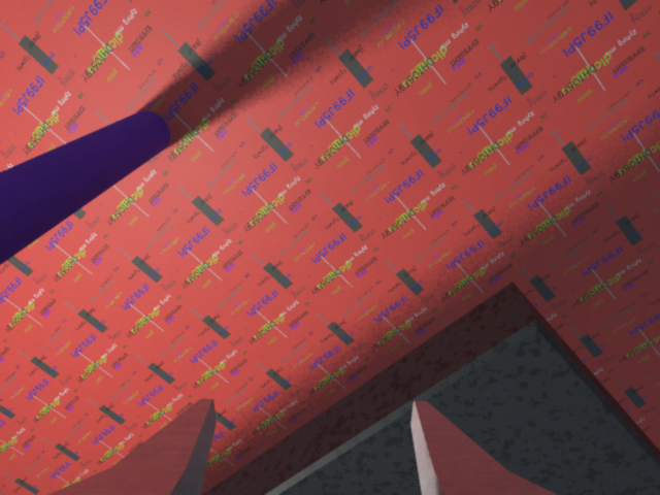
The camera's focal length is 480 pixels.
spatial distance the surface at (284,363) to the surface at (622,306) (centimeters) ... 84.2
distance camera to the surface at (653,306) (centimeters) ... 115
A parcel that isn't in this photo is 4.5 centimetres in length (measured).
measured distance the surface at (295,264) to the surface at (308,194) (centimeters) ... 17.7
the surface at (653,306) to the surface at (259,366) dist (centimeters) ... 97.9
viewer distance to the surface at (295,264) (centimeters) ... 113.1
